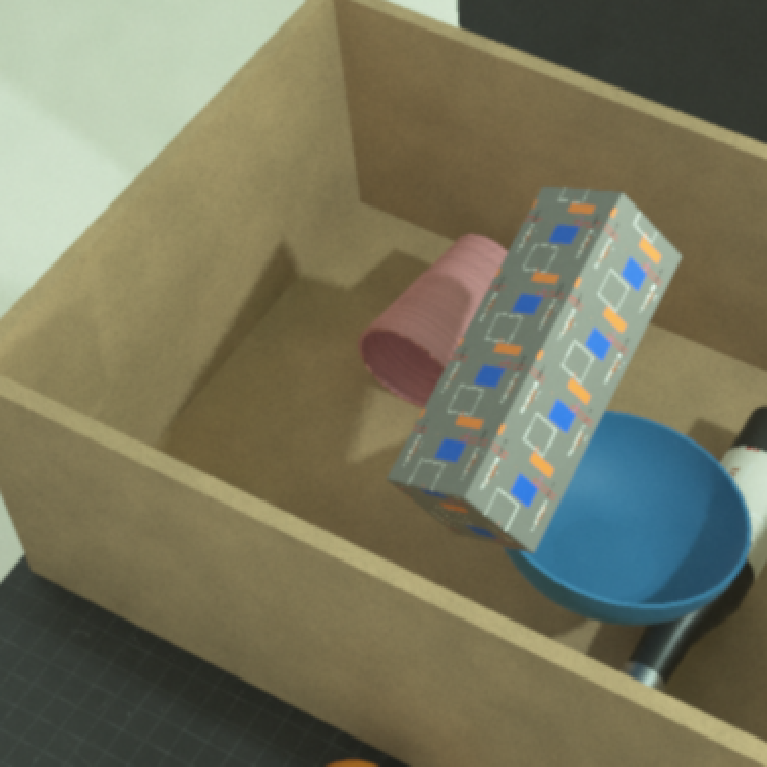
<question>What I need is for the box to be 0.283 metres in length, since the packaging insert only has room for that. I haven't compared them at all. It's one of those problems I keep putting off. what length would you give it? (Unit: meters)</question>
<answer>0.225 metres</answer>
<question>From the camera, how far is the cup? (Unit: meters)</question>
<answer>1.388 metres</answer>
